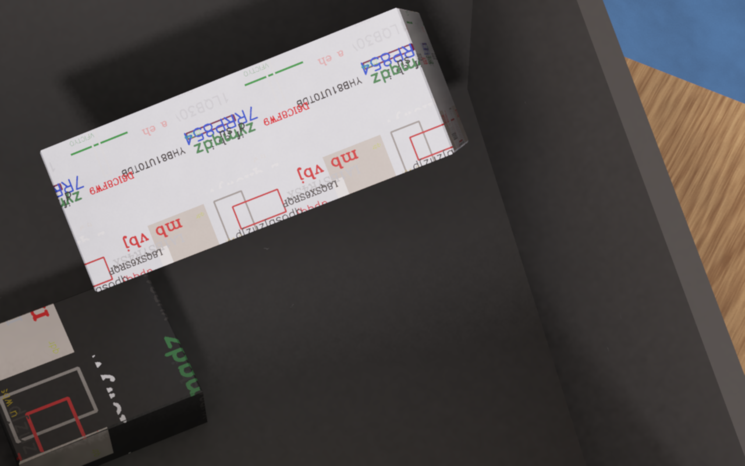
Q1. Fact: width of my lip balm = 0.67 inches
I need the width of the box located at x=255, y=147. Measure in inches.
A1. 2.4

